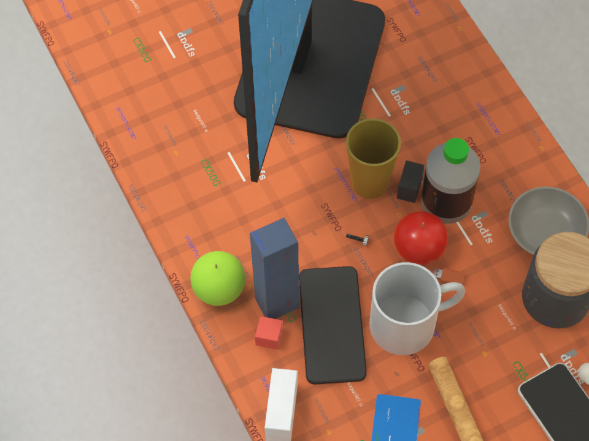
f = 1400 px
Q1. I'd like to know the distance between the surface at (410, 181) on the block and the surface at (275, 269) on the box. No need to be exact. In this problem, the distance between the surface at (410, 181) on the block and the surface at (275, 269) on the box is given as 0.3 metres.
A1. 0.3 metres

